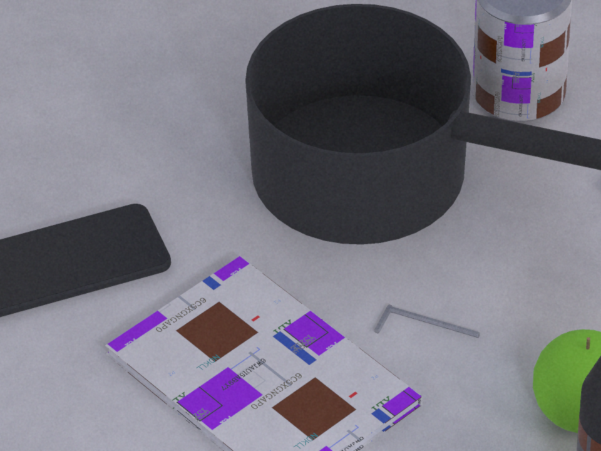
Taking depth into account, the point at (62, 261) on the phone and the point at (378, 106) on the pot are 0.29 m apart.
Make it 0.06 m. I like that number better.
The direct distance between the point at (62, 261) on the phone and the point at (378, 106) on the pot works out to 0.29 m.
